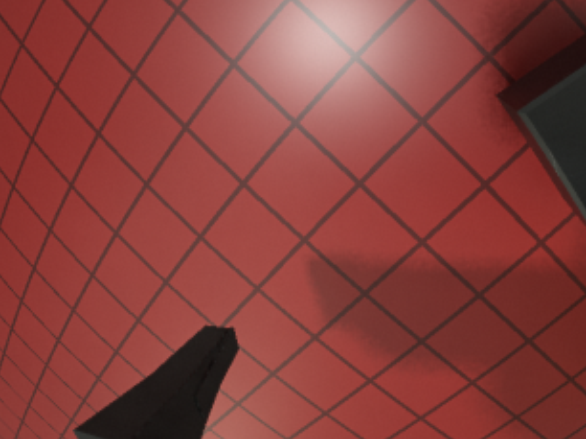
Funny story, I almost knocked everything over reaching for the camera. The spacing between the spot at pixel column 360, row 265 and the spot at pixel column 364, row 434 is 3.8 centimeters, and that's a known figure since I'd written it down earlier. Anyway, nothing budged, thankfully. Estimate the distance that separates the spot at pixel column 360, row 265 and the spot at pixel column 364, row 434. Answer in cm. 3.8 cm
